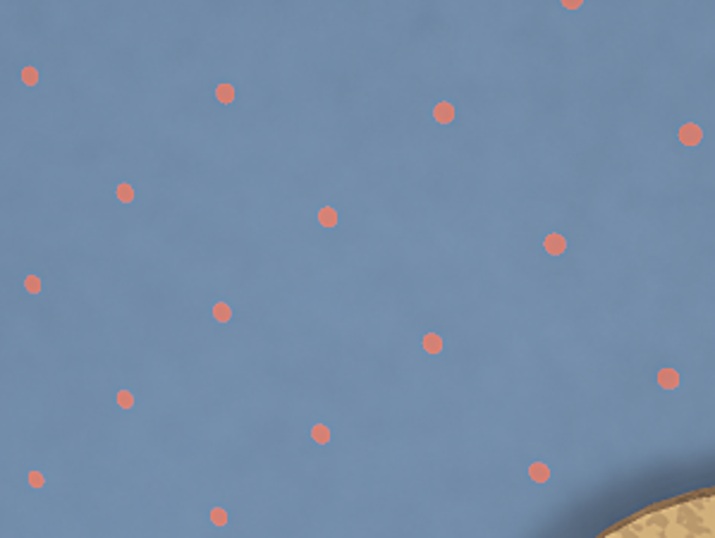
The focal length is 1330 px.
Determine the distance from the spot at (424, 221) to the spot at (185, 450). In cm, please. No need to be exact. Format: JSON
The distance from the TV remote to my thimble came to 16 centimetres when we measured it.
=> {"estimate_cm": 6}
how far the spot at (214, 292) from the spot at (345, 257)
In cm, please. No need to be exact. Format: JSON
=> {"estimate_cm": 3}
